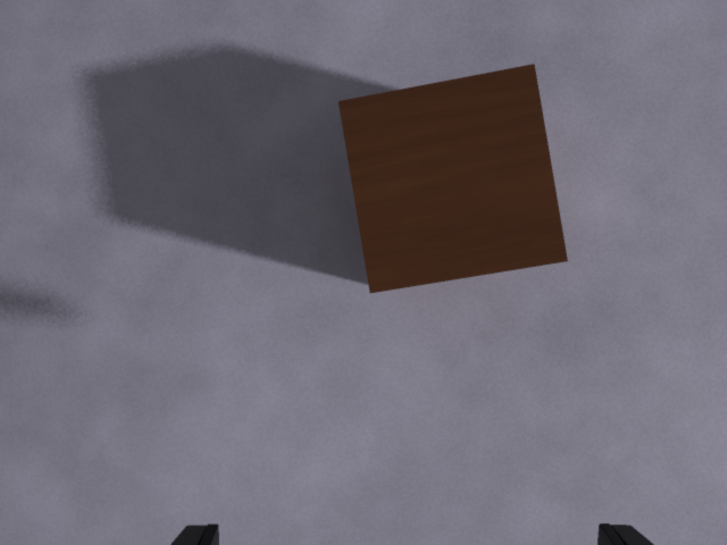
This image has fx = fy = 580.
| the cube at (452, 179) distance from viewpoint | 13 centimetres |
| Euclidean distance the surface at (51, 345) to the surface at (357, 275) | 10 centimetres |
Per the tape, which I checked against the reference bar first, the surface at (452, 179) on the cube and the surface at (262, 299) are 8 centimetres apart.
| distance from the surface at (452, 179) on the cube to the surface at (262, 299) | 8 centimetres |
